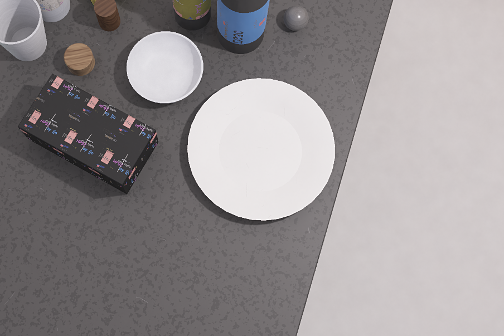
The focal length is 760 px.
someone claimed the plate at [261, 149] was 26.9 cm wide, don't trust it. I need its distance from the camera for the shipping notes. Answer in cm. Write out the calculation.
Actual size: about 22.2 cm
Edge pixels: (209, 97), (312, 200)
Apparent size = sqrt((312 - 209)^2 + (200 - 97)^2) = 146 px
Depth = focal length * actual size / apparent size = 760 * 22.2 / 146 = 115.6 cm
